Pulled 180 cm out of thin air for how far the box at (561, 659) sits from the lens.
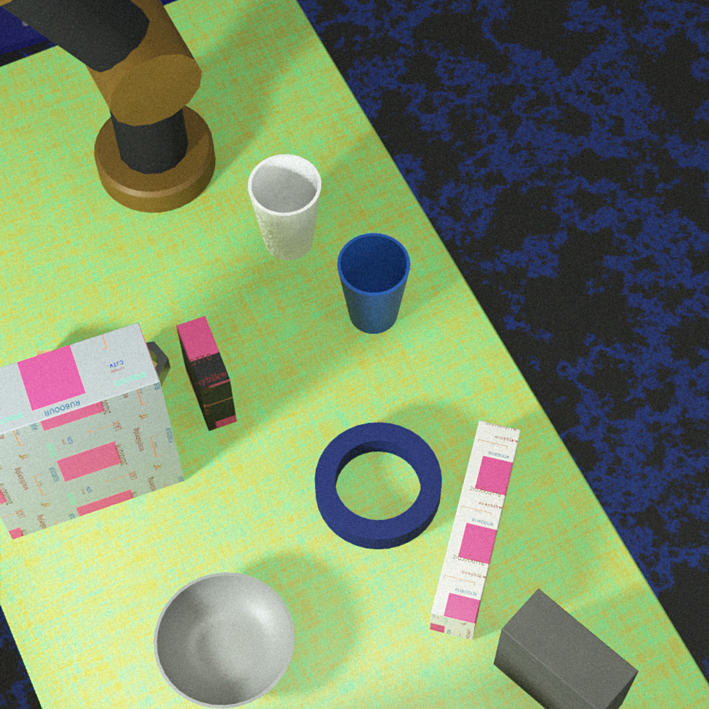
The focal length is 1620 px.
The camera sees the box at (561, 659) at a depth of 127 cm.
